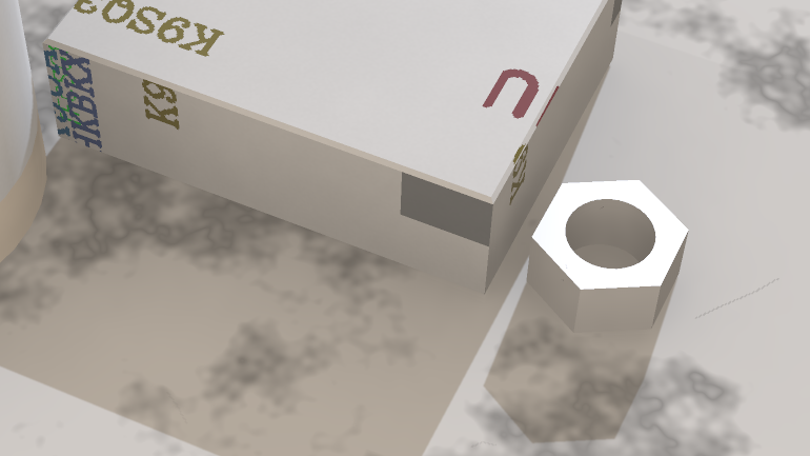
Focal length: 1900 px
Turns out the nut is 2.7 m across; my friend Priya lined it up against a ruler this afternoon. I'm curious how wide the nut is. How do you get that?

2.7 m can't be right, so I'll go by the picture.
Distance from the camera ~ 35.3 cm
Edges: (540, 223), (670, 288)
Size in pixels = sqrt((670 - 540)**2 + (288 - 223)**2) = 145 px
Physical size = distance from the camera * size in pixels / focal length = 35.3 * 145 / 1900 = 2.7 cm
